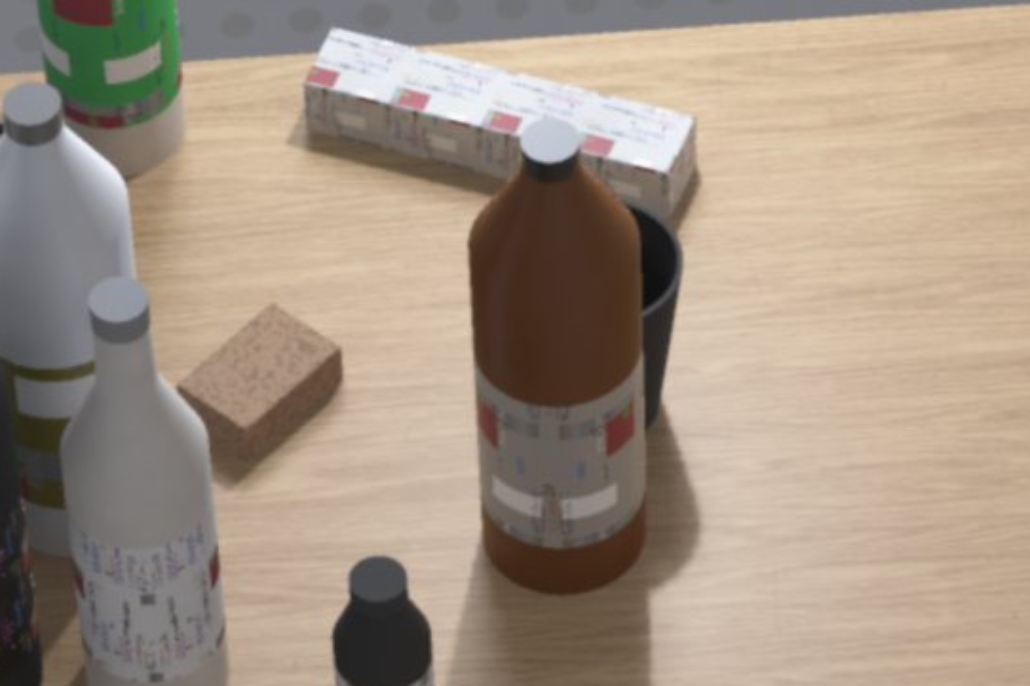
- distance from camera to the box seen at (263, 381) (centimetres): 401
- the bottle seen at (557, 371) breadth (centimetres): 9
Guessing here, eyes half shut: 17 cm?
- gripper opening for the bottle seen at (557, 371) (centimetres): 9
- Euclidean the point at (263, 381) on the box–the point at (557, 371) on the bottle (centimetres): 26
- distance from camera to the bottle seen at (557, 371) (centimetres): 379
